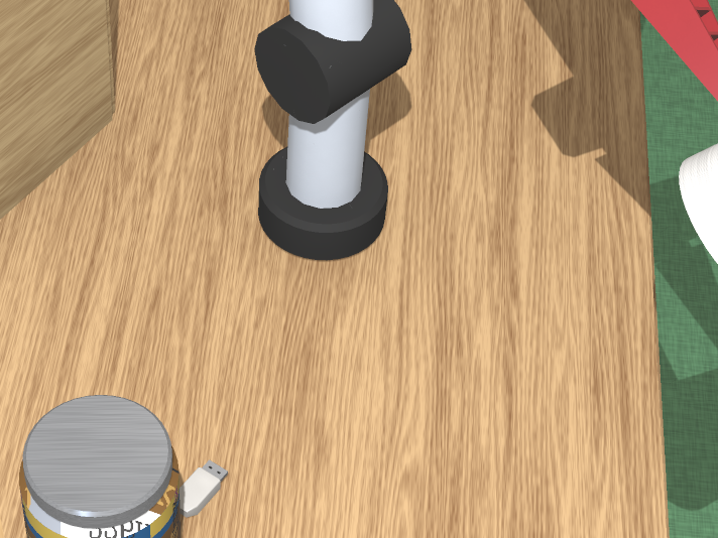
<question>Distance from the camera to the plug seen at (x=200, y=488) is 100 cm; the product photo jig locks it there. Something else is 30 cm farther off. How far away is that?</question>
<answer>130 cm</answer>
